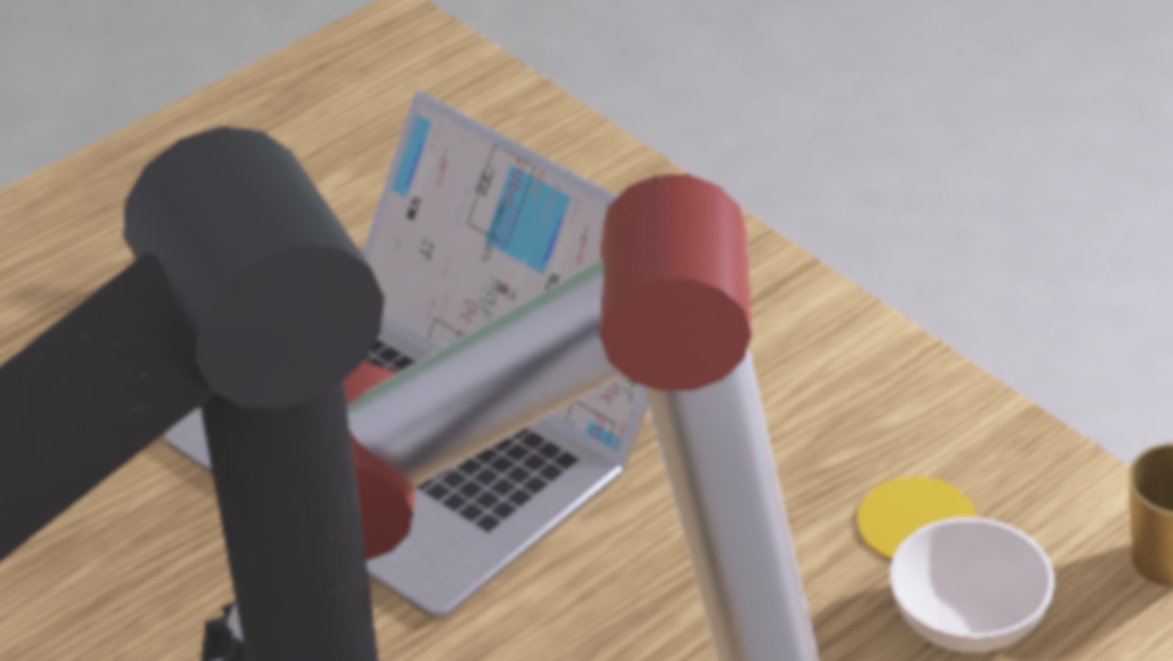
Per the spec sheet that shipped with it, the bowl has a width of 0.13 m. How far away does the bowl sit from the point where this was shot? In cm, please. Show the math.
Actual span ≈ 13.0 cm (your figure)
Edge pixels: (891, 585), (1053, 585)
Span in the image = 1053 - 891 = 162 px
Focal length ≈ 2560 px
Depth = focal length · actual span / span in the image = 2560 · 13.0 / 162 = 205.4 cm
